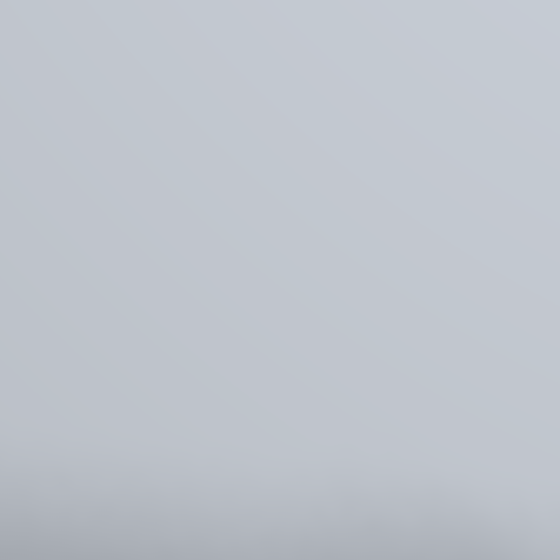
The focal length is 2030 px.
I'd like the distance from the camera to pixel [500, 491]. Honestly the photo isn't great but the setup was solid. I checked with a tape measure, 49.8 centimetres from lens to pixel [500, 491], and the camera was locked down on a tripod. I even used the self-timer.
No need to estimate: it's 49.8 centimetres.

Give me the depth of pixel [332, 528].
The camera is 51.4 centimetres from pixel [332, 528].

